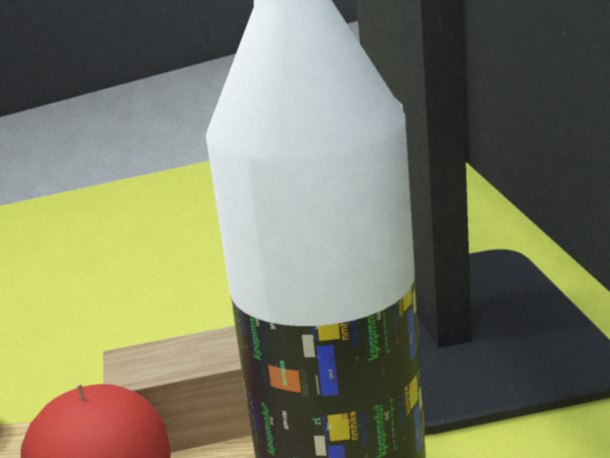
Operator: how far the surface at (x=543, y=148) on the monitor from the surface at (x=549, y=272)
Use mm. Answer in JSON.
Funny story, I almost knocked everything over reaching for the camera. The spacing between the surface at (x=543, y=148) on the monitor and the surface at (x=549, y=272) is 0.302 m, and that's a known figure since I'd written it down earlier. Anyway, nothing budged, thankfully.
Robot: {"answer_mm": 302}
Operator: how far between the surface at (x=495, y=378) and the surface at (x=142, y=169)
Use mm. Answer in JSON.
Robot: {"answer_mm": 2466}
